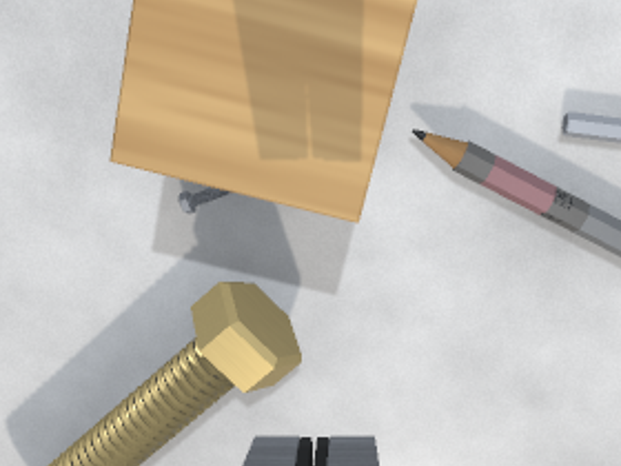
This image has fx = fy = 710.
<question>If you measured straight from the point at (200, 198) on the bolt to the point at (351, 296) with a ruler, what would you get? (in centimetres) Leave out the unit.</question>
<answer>5.7</answer>
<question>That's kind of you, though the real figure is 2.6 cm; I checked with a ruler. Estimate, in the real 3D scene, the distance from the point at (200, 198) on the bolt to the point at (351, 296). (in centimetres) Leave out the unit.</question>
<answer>2.6</answer>
